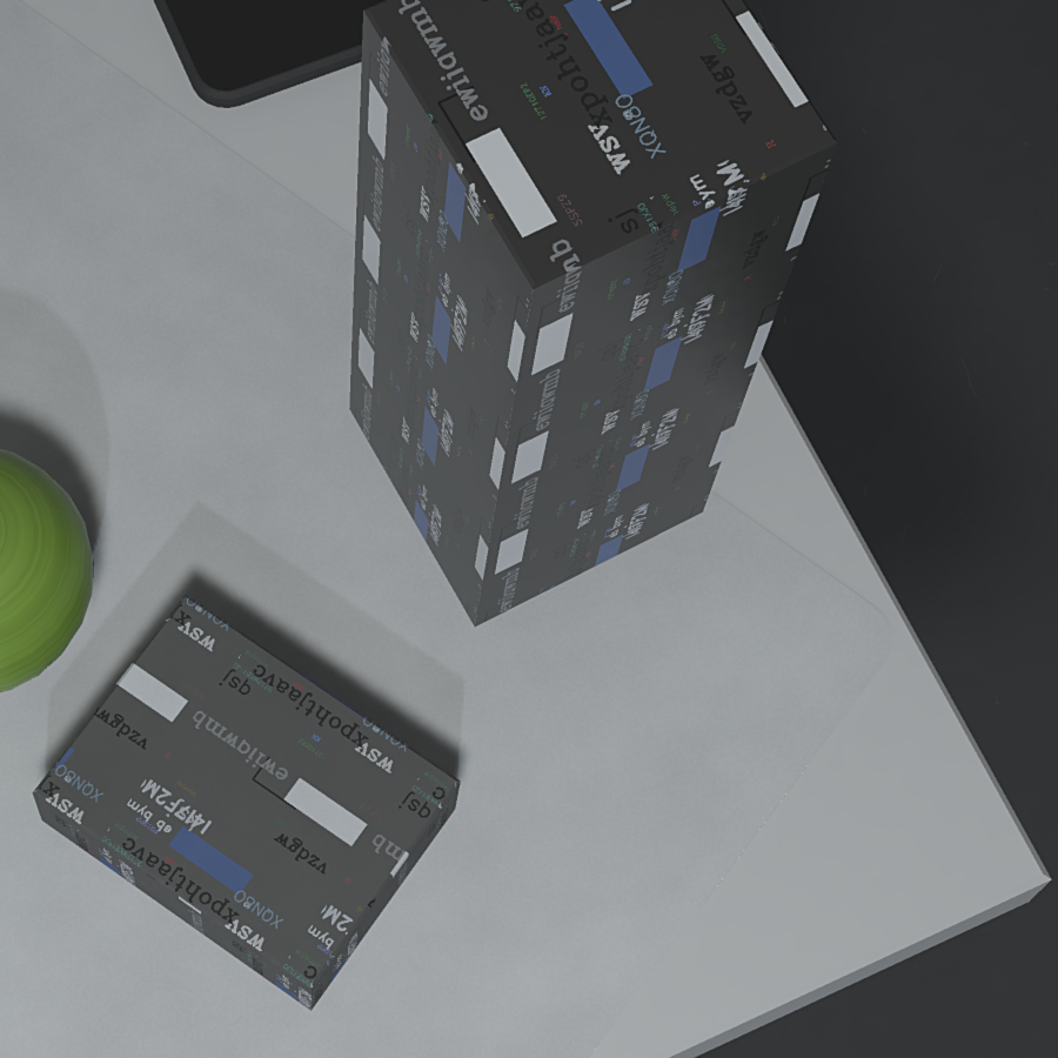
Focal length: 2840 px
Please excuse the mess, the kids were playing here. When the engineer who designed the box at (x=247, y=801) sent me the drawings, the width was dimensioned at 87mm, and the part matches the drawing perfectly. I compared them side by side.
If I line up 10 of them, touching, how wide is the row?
Going by the figure you gave, it's 870mm.

